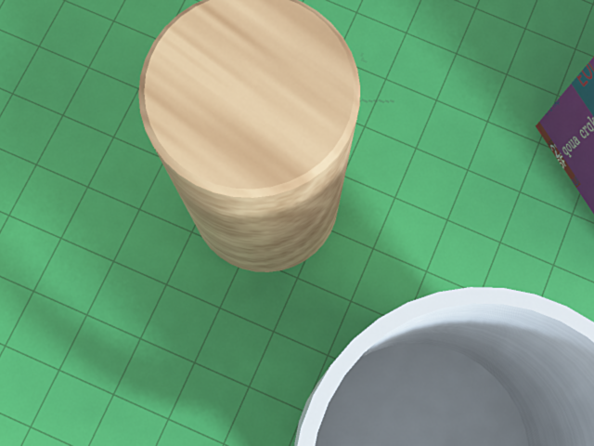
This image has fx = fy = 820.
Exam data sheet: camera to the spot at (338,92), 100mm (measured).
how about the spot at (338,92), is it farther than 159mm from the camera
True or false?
false
